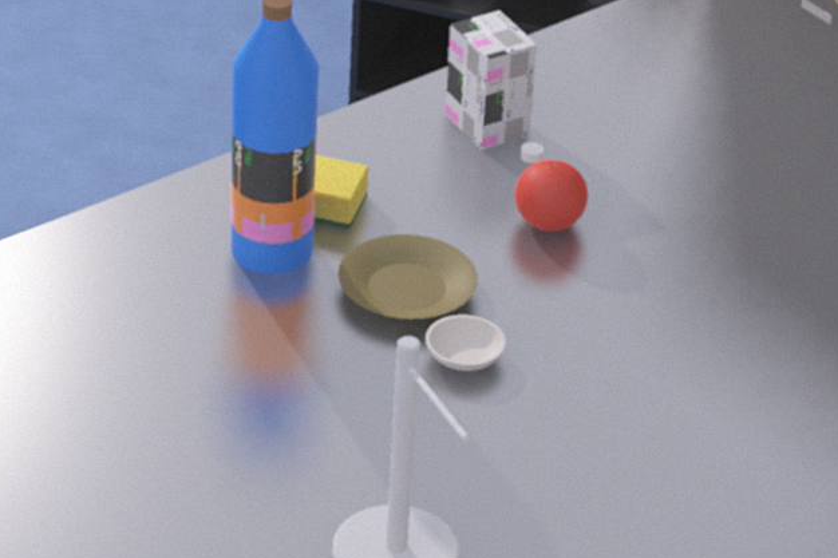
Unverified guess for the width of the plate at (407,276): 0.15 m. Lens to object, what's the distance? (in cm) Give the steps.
Physical size ≈ 14.4 cm
Endpoints: (339, 276), (477, 276)
Apparent size = 477 - 339 = 138 px
Focal length ≈ 2810 px
Distance = focal length * physical size / apparent size = 2810 * 14.4 / 138 = 293.2 cm
